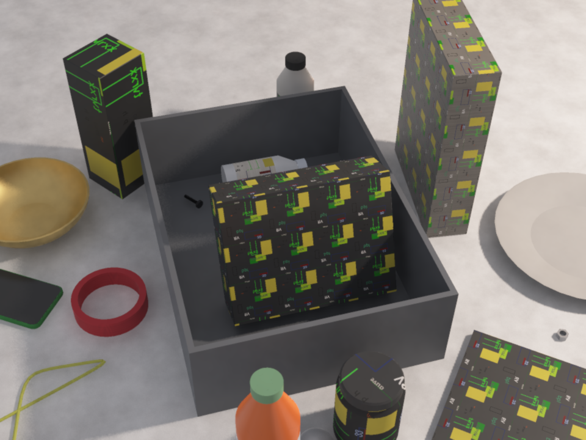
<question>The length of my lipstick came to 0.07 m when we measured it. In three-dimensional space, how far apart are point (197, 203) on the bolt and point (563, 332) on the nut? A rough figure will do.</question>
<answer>Just about 0.51 m.</answer>
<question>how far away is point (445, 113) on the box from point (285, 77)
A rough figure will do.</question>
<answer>That's roughly 0.3 m.</answer>
